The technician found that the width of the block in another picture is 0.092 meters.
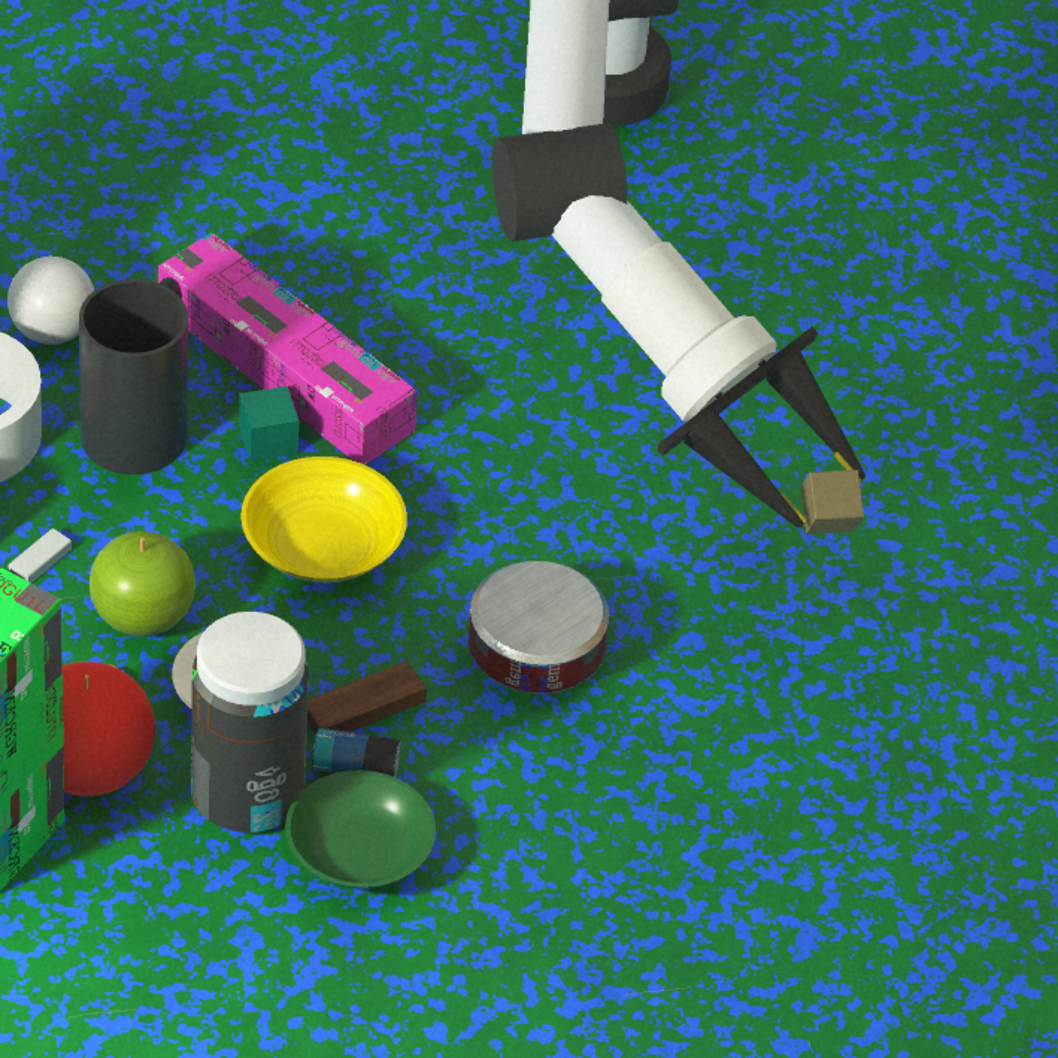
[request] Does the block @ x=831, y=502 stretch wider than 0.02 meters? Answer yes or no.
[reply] Yes
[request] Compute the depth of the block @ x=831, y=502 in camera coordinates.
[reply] 3.1 meters
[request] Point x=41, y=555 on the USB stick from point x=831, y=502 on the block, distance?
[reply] 0.49 meters
